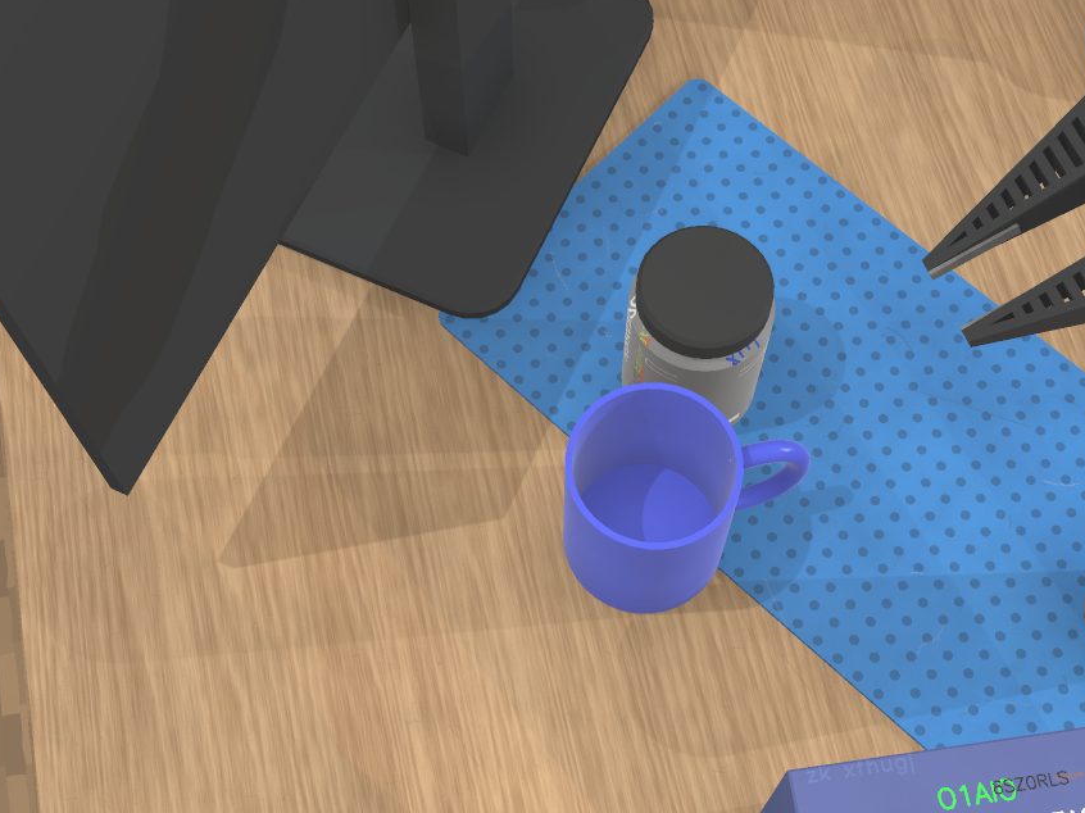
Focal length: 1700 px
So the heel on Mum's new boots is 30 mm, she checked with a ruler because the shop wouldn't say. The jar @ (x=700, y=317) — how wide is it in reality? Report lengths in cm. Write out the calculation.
Depth ≈ 74.1 cm
Edge pixels: (629, 299), (768, 338)
Span in pixels = √((768 − 629)² + (338 − 299)²) = 144 px
True span = depth × span in pixels ÷ focal length = 74.1 × 144 ÷ 1700 = 6.3 cm
